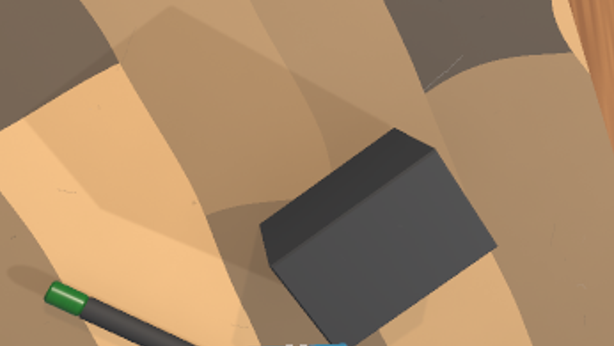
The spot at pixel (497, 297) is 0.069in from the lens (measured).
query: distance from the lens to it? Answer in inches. 0.069in can't be right. It looks like about 10.3in.
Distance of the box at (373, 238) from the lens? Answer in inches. 7.8in
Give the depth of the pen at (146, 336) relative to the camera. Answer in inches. 9.2in
